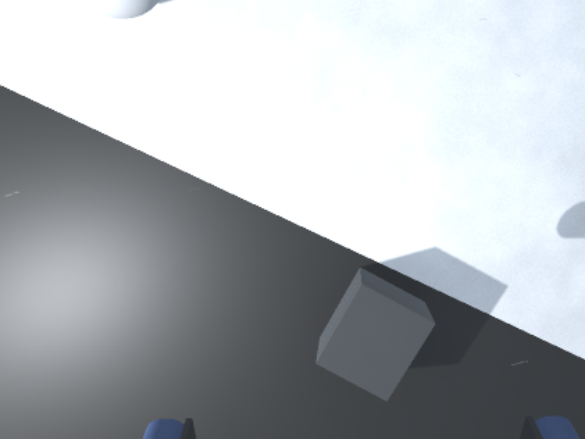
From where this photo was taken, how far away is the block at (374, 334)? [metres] Roughly 0.191 m
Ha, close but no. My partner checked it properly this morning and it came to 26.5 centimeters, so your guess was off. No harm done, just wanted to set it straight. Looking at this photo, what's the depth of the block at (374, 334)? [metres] 0.265 m
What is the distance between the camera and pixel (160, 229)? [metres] Roughly 0.312 m
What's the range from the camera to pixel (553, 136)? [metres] Roughly 0.272 m
